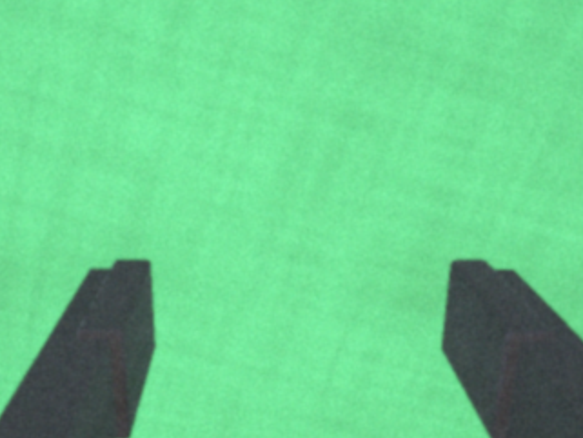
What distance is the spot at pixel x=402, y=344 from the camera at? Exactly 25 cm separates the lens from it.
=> 25 cm, going by the figure you gave.
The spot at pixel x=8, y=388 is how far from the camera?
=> The camera is 24.7 cm from the spot at pixel x=8, y=388.
